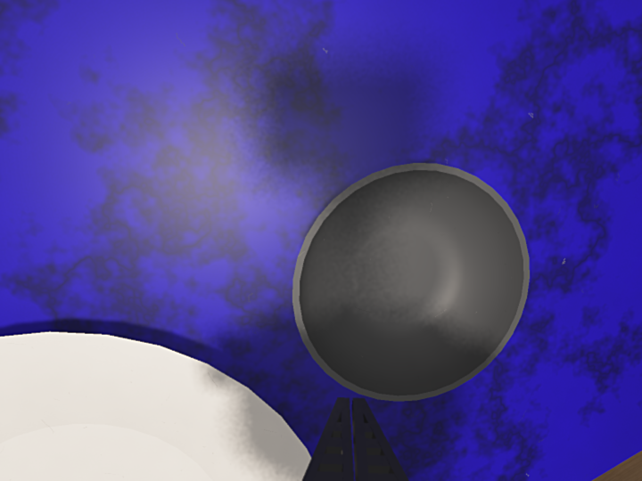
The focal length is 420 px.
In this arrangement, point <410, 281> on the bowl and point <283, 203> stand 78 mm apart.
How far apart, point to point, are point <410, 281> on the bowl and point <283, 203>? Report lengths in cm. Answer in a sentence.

It comes to 7.8 centimetres.

